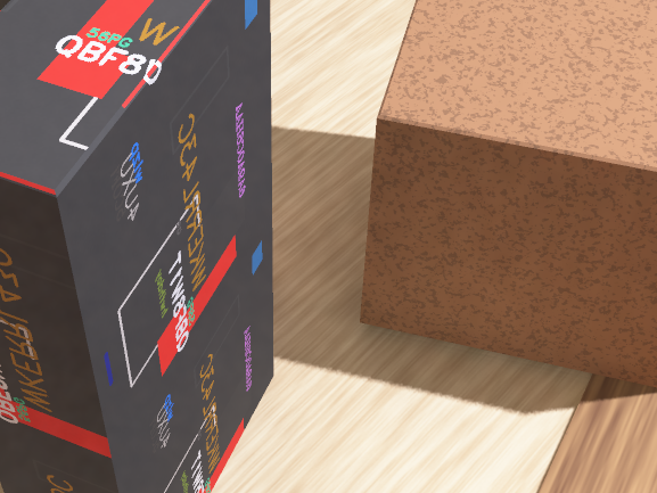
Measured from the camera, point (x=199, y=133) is 25 cm away.
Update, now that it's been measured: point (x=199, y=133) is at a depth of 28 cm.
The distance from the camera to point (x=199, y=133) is 28 cm.
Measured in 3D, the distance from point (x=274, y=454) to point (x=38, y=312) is 17 cm.
